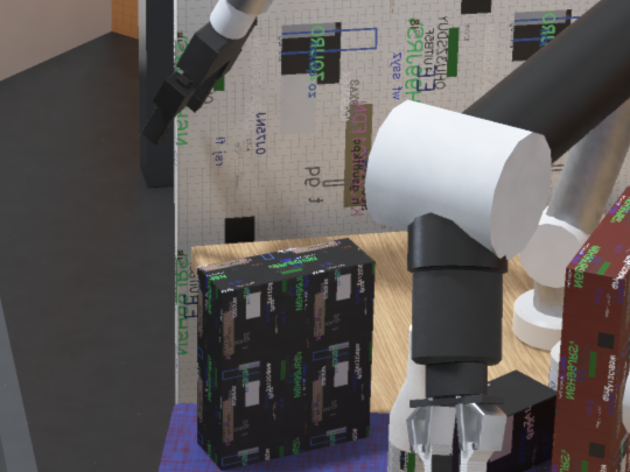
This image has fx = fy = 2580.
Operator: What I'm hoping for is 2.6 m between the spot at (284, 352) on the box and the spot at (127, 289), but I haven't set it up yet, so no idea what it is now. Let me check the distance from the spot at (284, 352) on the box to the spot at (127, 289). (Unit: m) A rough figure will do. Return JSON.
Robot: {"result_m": 2.3}
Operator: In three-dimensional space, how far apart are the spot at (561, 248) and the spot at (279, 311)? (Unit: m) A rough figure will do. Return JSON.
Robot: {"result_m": 0.4}
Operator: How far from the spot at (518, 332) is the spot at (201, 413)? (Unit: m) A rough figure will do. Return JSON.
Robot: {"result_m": 0.4}
